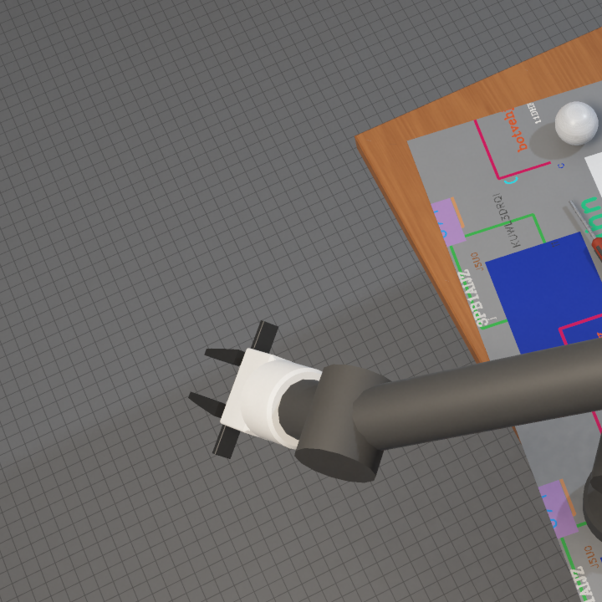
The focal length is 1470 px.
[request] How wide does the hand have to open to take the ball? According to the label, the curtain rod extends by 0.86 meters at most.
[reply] 0.04 meters
